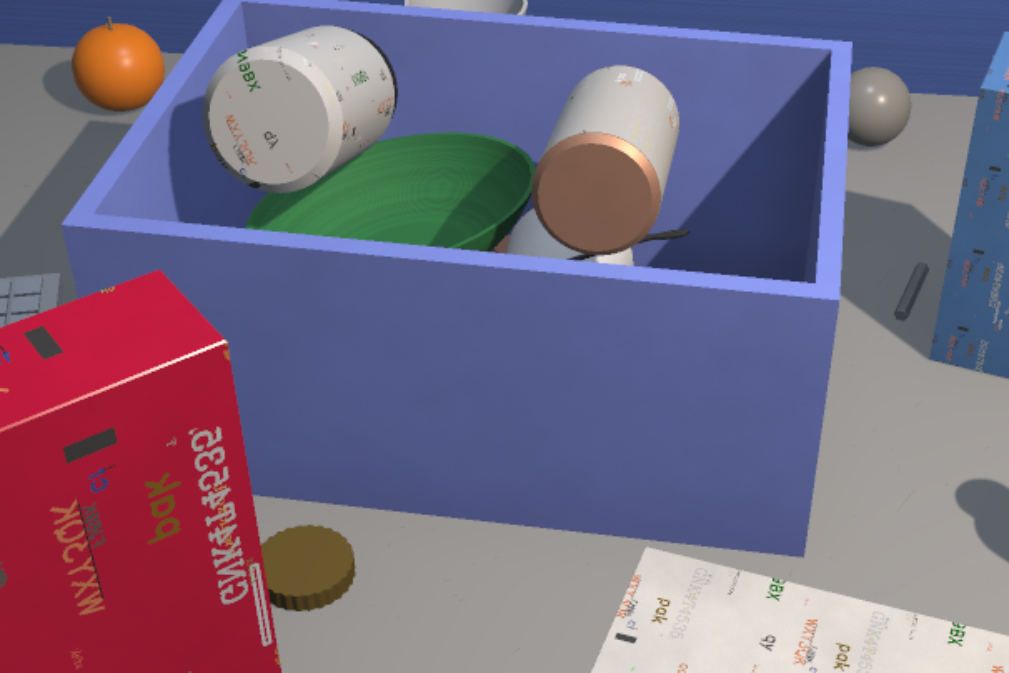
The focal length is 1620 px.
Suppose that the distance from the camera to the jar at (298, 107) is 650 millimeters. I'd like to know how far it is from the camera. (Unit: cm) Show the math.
Distance from the camera = 65.0 cm (from the question)
Answer: 65.0 cm
